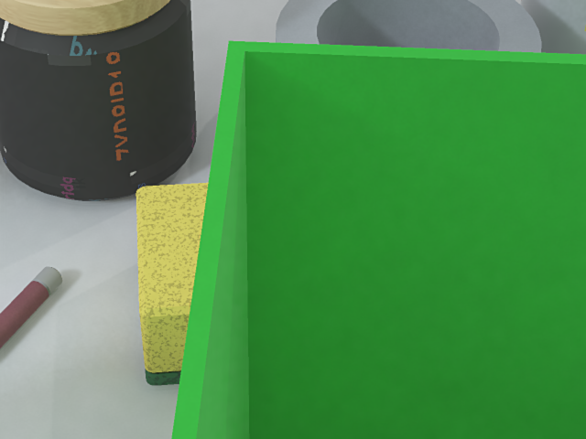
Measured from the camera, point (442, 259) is 33.4 cm away.
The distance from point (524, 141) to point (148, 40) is 19.5 cm.
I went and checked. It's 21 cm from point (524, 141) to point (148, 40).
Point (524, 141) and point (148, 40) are 21 cm apart.
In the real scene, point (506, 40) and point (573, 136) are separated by 23.2 cm, point to point.
